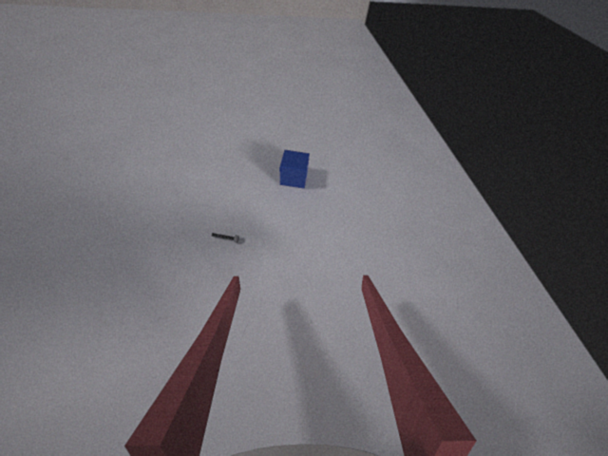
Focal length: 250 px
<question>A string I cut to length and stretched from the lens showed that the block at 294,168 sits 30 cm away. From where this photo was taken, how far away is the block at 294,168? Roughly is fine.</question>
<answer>30 cm</answer>
